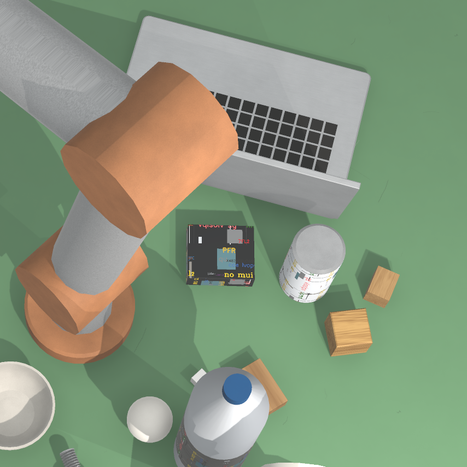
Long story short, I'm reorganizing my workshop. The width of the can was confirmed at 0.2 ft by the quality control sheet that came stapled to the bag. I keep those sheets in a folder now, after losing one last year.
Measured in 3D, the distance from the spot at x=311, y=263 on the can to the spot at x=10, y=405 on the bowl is 1.3 ft.
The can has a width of 0.2 ft.
